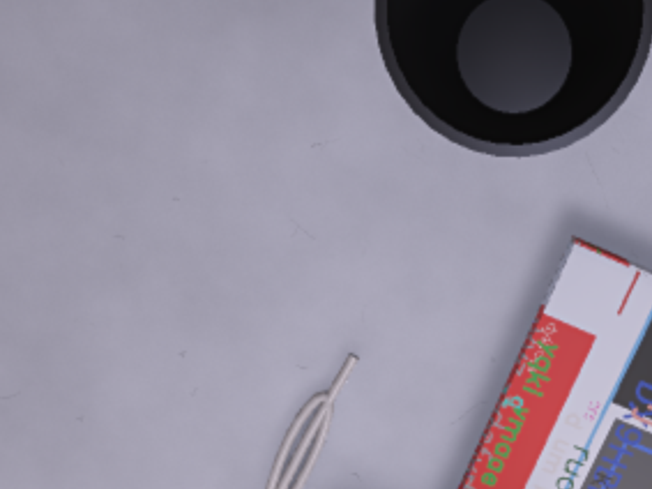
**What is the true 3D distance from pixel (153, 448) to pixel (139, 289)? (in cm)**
6.7

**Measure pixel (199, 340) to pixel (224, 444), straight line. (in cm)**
4.4

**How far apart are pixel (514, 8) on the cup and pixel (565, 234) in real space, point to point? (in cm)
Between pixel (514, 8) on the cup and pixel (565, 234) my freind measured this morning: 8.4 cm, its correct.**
8.4

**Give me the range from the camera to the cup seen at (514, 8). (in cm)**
30.6

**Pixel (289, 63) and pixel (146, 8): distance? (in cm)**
5.5

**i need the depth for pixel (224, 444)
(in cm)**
35.7

